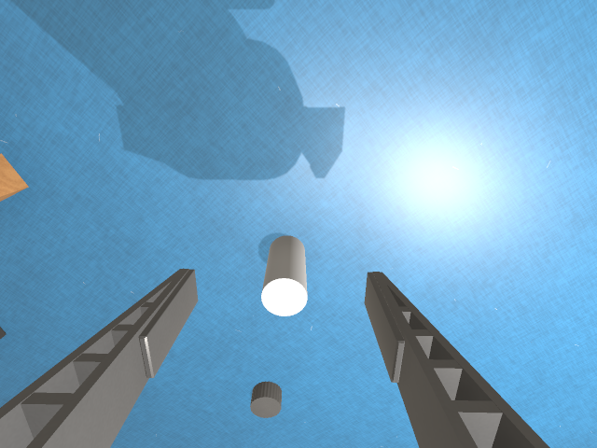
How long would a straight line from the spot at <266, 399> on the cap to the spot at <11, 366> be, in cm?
29.6 centimeters

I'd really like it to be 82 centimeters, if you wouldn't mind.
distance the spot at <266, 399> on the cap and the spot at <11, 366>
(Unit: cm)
29.6 centimeters

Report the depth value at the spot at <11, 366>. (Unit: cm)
34.7 centimeters

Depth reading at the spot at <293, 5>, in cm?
21.4 centimeters

